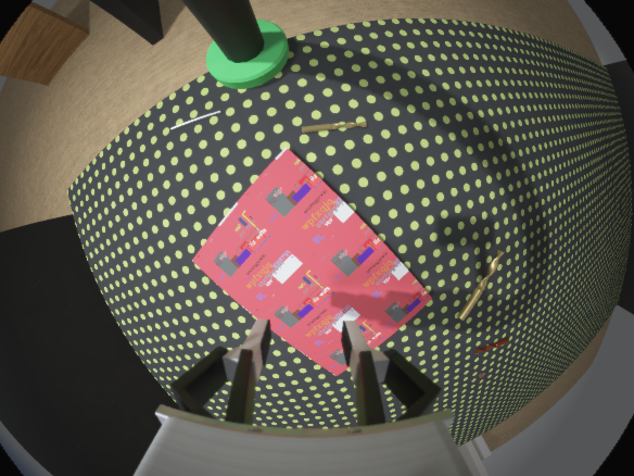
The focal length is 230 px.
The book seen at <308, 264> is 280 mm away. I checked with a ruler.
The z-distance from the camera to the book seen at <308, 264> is 280 mm.
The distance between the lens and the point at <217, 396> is 351 mm.
